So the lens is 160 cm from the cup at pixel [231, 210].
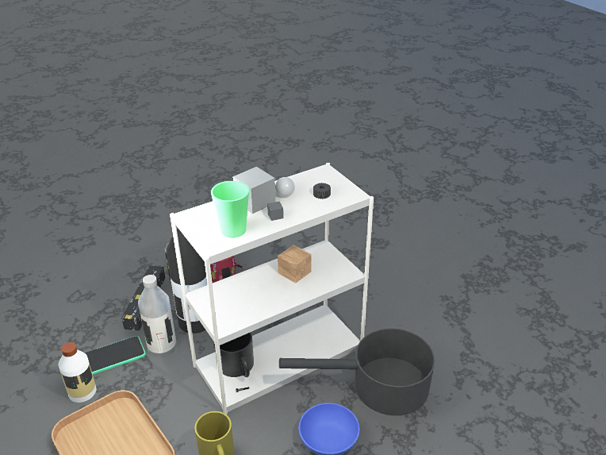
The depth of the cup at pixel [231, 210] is 160 cm.
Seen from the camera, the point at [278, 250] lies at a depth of 259 cm.
